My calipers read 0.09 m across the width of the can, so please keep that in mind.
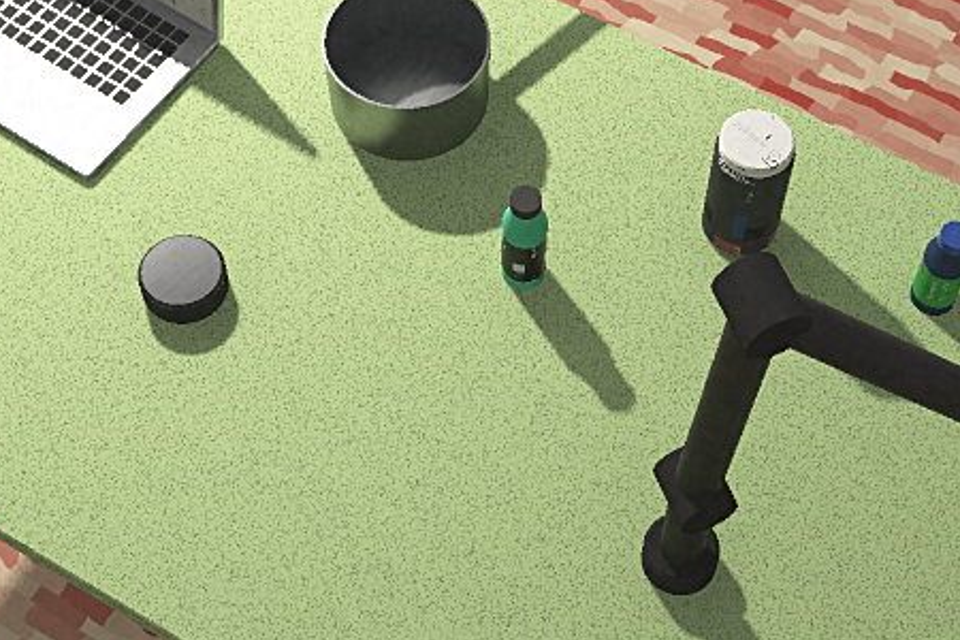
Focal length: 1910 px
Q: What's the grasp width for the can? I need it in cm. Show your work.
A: Physical span = 9.0 cm (from the question)
Answer: 9.0 cm
